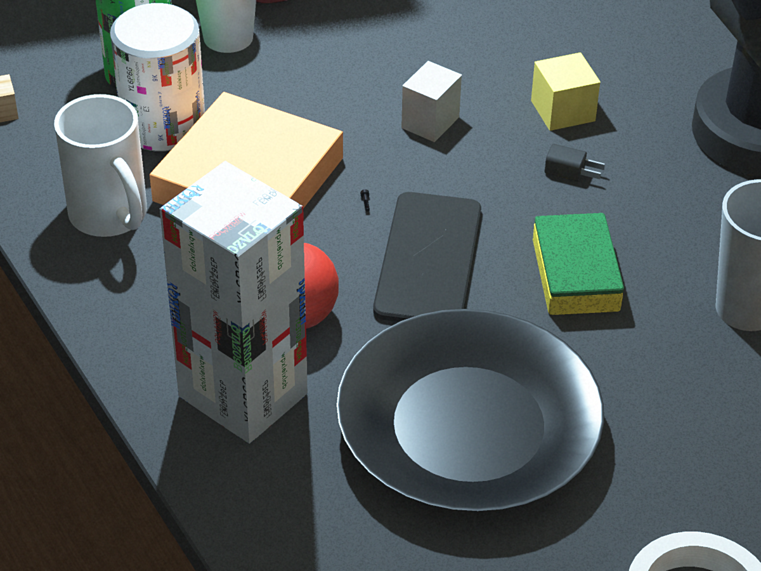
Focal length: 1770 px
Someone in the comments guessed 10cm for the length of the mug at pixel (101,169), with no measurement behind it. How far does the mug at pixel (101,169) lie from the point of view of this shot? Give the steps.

Actual size ≈ 11.6 cm
Edge pixels: (92, 95), (112, 235)
Size in the image = sqrt((112 - 92)^2 + (235 - 95)^2) = 141 px
Depth = focal length * actual size / size in the image = 1770 * 11.6 / 141 = 145.6 cm
